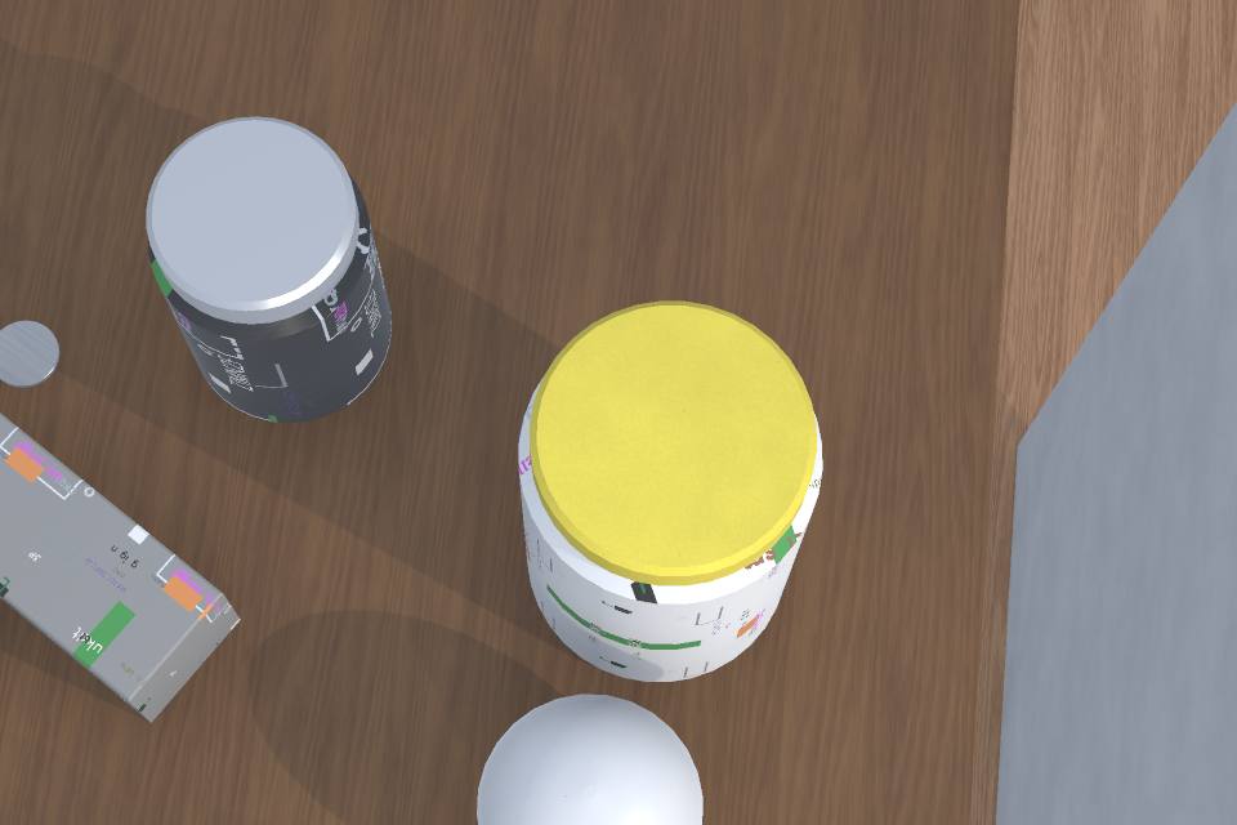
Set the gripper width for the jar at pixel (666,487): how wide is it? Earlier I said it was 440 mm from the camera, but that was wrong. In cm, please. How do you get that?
Depth: about 61.9 cm
Endpoints: (521, 491), (818, 491)
Size in the image = 818 - 521 = 297 px
Focal length: about 2300 px
Physical size = depth * size in the image / focal length = 61.9 * 297 / 2300 = 8.0 cm
